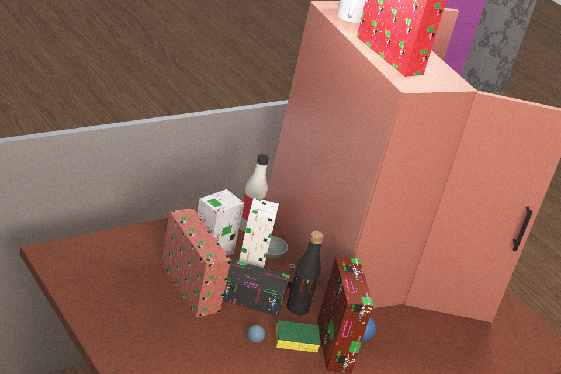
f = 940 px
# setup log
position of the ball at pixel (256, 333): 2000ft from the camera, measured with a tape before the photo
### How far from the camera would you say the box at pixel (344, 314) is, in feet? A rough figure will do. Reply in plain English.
Around 7ft.

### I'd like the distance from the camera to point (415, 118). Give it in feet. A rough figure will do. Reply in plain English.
The depth is 7ft.

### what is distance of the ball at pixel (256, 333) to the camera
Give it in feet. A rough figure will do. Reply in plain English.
It looks closer to 7ft, so I'd double-check that 2000ft.

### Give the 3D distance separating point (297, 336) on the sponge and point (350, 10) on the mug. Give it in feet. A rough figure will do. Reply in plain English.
3ft

